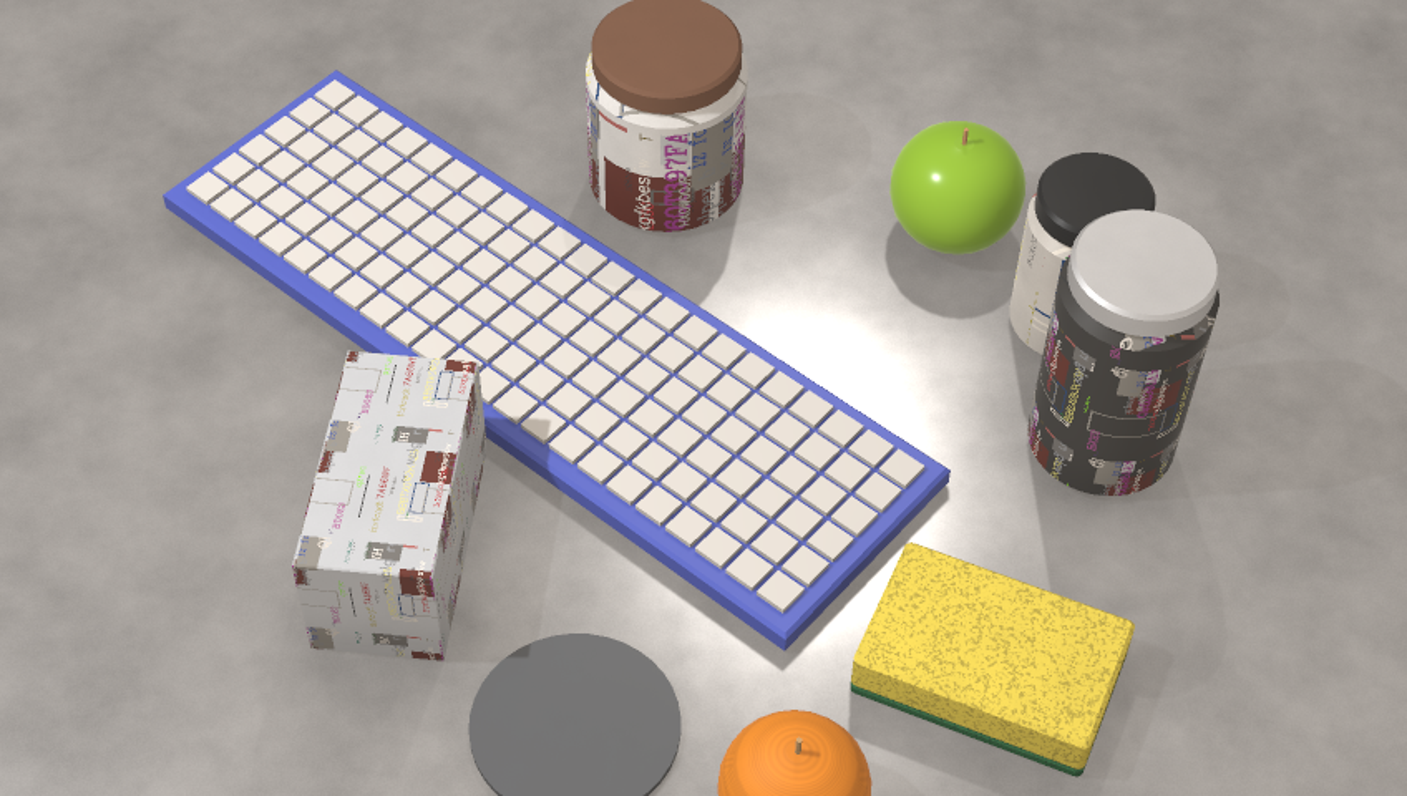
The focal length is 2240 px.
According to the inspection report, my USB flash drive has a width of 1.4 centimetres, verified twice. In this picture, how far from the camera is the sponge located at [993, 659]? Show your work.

True span ≈ 7.8 cm
Opposite edges: (961, 734), (1019, 580)
Span in the image = sqrt((1019 - 961)^2 + (734 - 580)^2) = 165 px
Distance = focal length * true span / span in the image = 2240 * 7.8 / 165 = 105.9 cm
